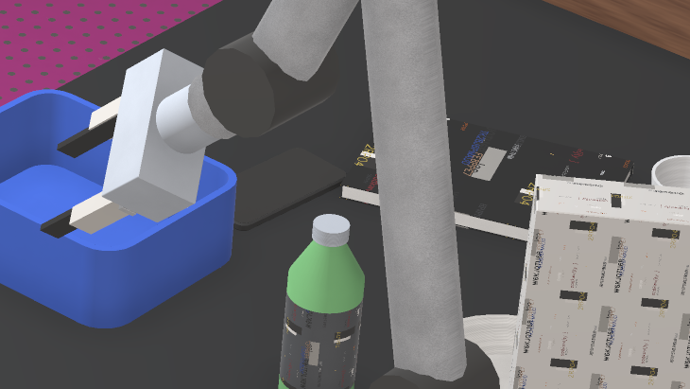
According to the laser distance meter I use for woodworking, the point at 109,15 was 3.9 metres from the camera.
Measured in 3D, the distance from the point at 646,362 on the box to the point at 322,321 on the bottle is 0.25 metres.
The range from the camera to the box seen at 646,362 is 2.08 metres.
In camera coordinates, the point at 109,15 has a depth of 3.9 metres.
